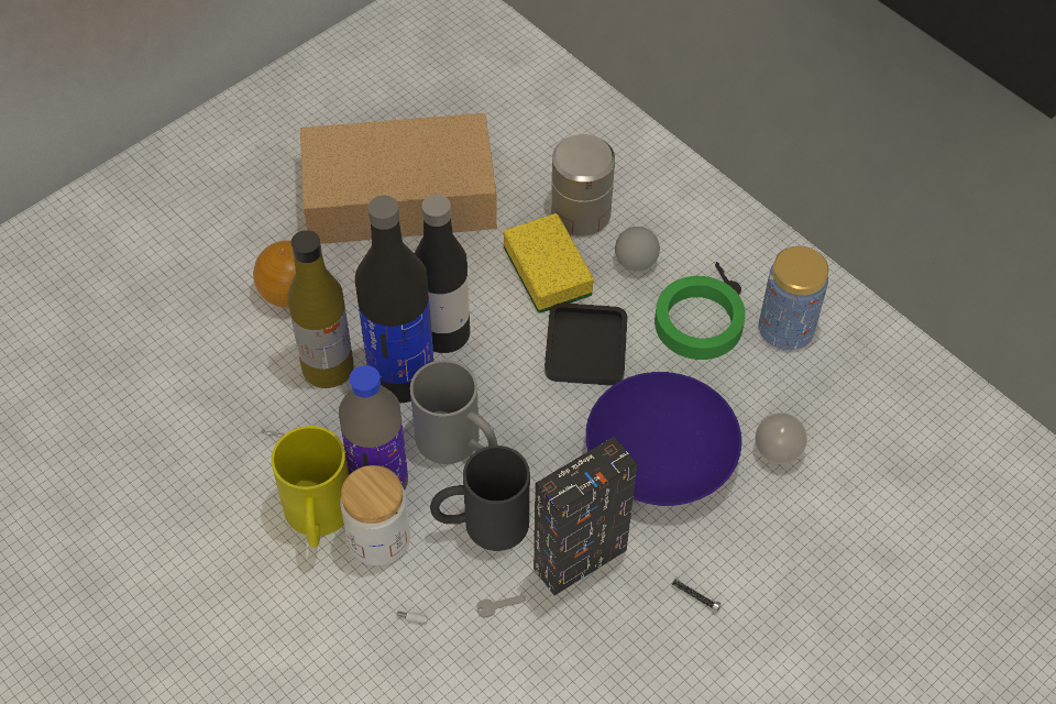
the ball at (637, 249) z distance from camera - 1.85 m.
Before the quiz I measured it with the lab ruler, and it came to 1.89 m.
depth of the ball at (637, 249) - 1.89 m.
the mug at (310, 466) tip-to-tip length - 0.12 m.
